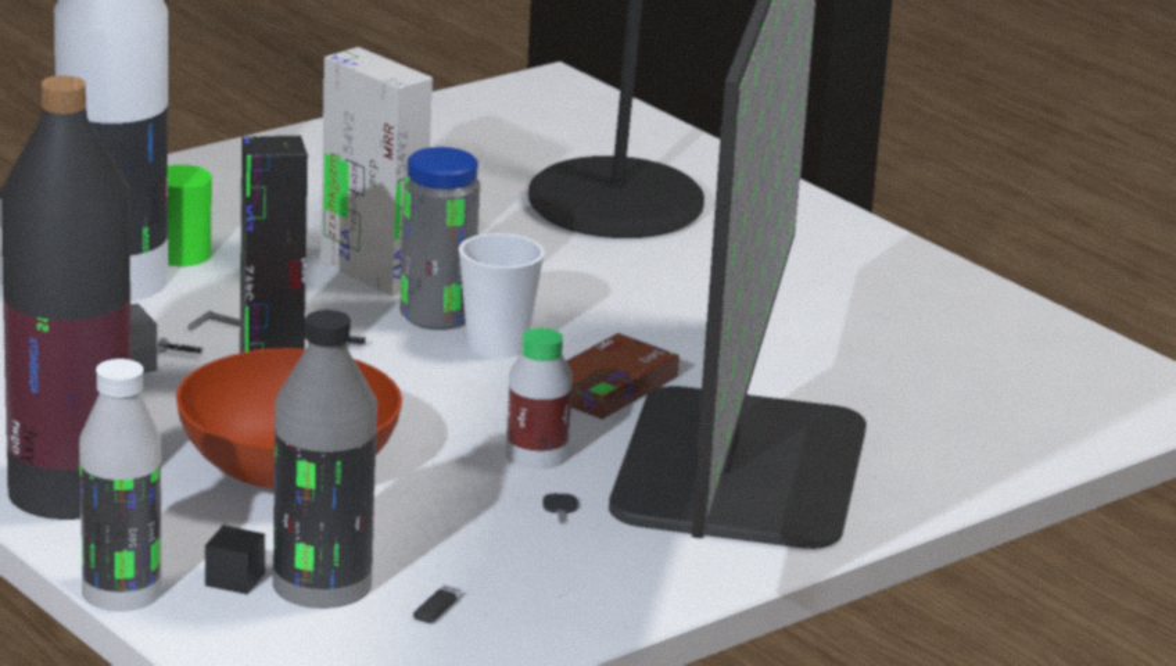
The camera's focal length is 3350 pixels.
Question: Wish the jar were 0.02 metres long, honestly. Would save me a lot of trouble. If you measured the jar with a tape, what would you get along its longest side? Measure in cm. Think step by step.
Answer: Distance from the camera ≈ 264.9 cm
Opposite edges: (437, 329), (442, 148)
Apparent size = √((442 − 437)² + (329 − 148)²) = 181 px
Real size = distance from the camera × apparent size ÷ focal length = 264.9 × 181 ÷ 3350 = 14.3 cm
